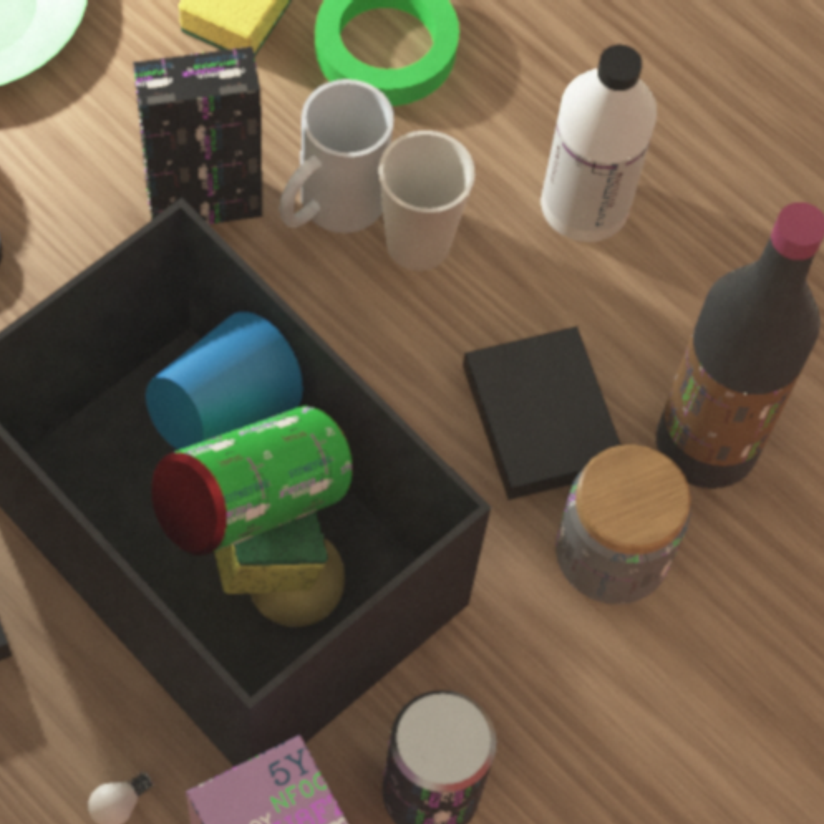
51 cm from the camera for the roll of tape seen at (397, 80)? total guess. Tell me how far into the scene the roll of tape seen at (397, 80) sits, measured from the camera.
162 cm

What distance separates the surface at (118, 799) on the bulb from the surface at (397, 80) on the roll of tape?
60 cm

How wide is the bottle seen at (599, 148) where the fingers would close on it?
6 cm

